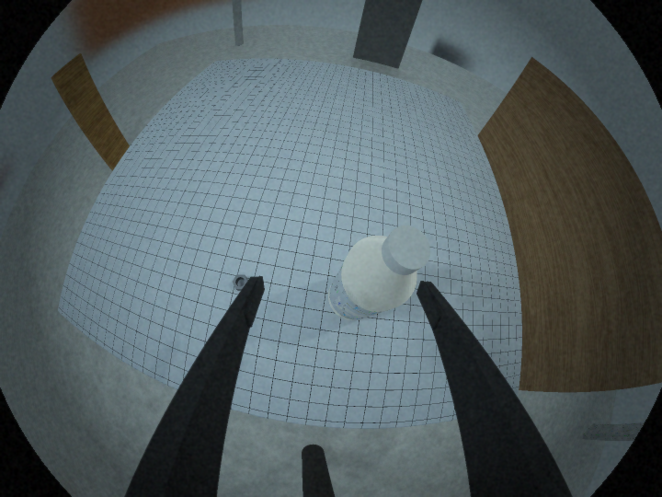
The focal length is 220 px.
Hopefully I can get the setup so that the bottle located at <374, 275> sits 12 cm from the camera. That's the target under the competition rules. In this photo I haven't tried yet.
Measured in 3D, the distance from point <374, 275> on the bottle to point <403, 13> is 277.8 cm.
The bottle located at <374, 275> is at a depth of 15.4 cm.
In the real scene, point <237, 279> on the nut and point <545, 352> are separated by 66.9 cm, point to point.
